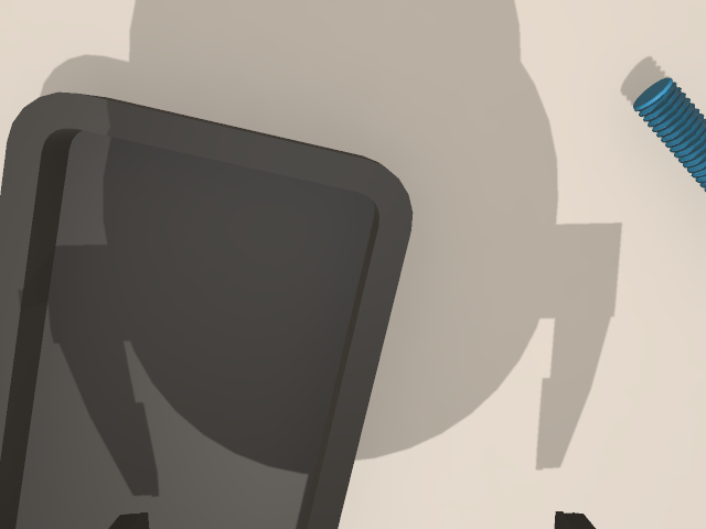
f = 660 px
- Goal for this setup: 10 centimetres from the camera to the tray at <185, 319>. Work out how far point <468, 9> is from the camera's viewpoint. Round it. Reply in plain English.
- 12 centimetres, roughly.
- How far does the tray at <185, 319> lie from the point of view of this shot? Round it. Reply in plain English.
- Roughly 13 centimetres from the viewpoint.
